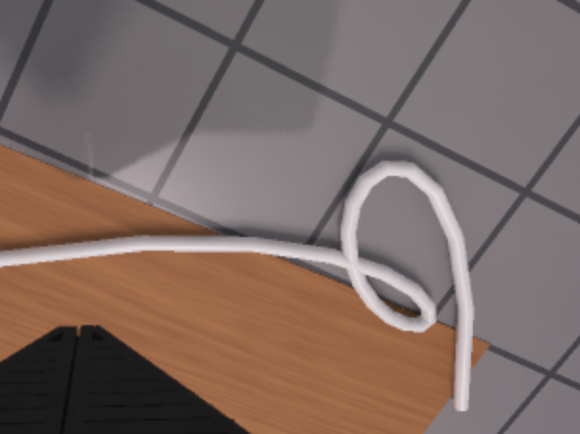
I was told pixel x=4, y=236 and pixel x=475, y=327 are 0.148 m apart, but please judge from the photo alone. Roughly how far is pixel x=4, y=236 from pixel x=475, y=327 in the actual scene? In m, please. 0.164
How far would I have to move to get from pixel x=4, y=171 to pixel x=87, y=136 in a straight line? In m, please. 0.028
